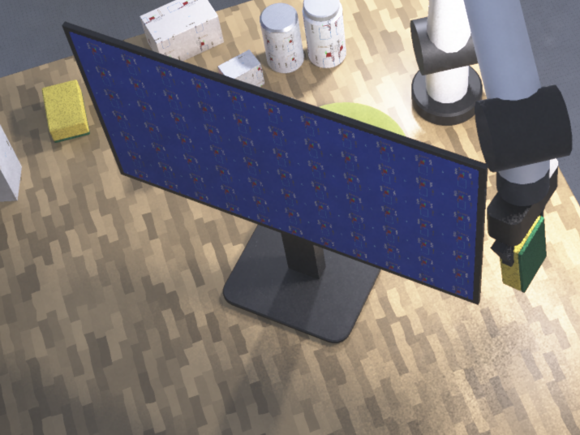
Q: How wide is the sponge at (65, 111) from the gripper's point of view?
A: About 0.07 metres
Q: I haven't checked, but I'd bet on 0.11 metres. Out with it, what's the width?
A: About 0.07 metres
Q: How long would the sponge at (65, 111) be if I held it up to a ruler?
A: About 0.1 metres
